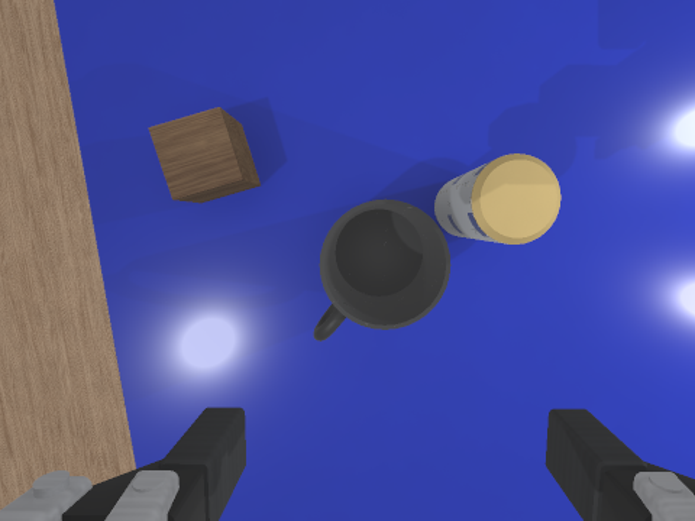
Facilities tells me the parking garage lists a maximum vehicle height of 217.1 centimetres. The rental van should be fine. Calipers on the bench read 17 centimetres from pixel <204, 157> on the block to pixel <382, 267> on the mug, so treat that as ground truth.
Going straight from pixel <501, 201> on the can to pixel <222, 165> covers 20.3 centimetres.
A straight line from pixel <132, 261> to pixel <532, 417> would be 39.7 centimetres long.
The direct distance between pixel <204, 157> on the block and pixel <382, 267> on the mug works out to 17 centimetres.
